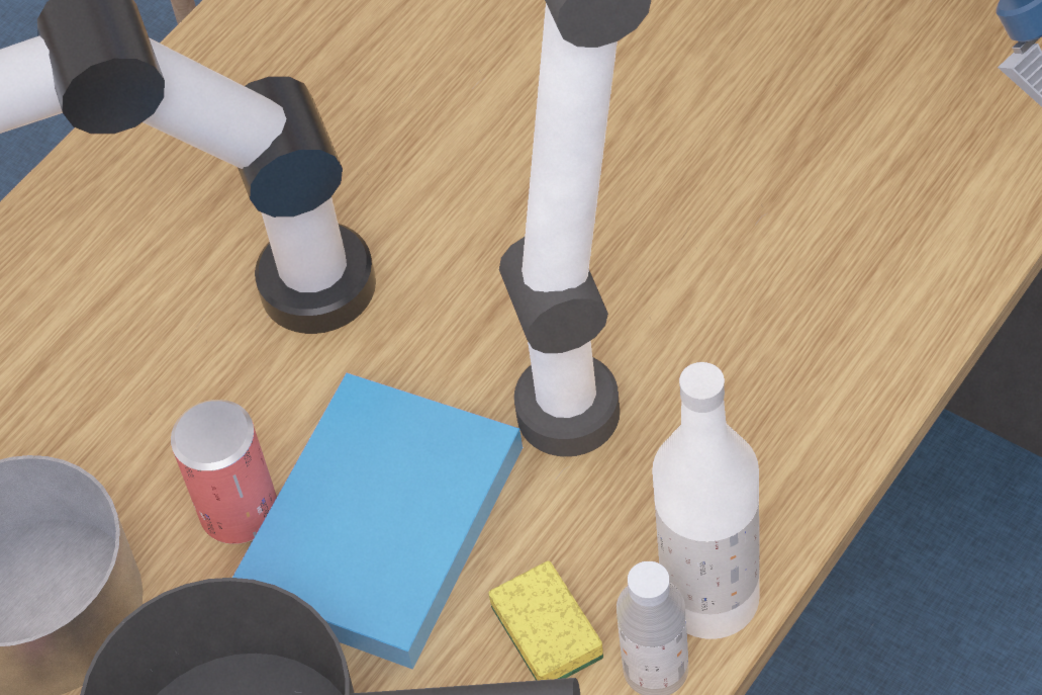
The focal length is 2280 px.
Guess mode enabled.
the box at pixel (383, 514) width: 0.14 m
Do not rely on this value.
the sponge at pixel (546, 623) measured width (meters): 0.06
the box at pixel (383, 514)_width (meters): 0.16
